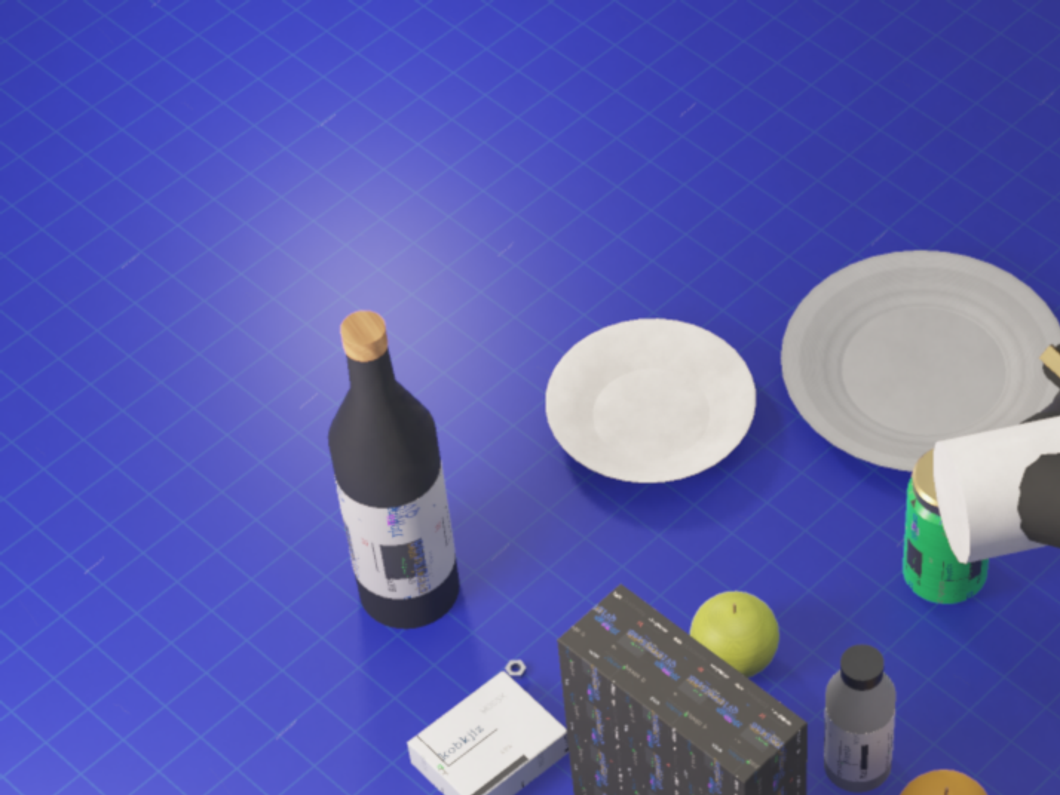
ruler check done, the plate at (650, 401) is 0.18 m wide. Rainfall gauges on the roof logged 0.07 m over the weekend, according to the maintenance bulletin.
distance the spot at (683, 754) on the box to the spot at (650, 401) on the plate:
0.53 m.
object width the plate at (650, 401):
0.18 m.
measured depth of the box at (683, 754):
2.06 m.
